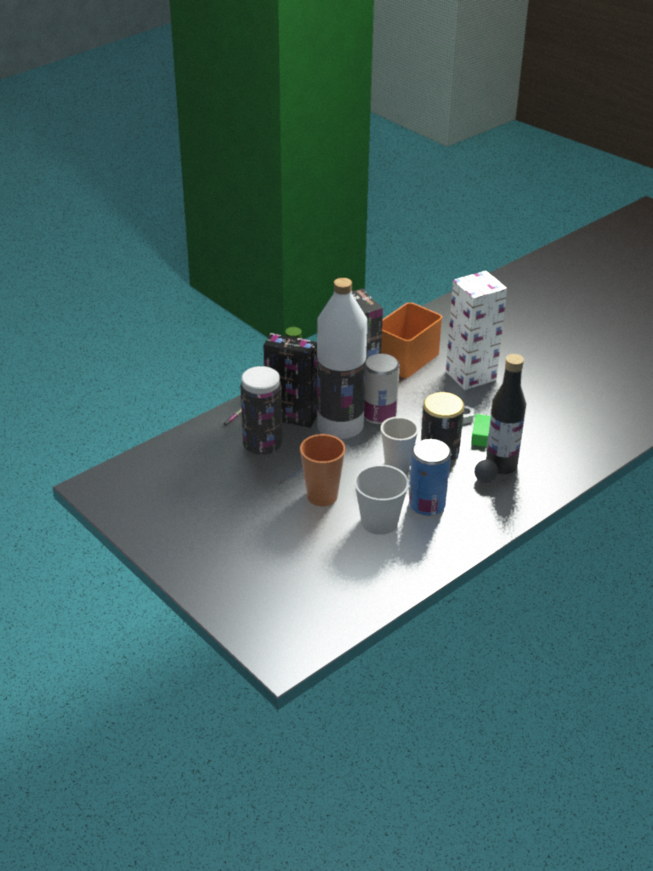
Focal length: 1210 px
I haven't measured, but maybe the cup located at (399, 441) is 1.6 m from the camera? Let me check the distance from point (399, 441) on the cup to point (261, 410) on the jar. around 0.25 m
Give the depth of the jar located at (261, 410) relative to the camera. around 2.15 m
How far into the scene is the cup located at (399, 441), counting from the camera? around 2.13 m
